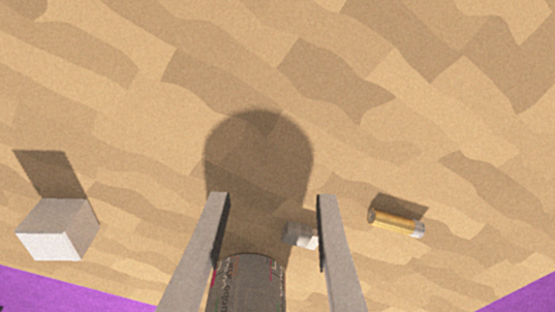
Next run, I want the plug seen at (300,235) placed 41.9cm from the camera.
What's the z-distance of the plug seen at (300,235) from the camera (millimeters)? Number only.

266

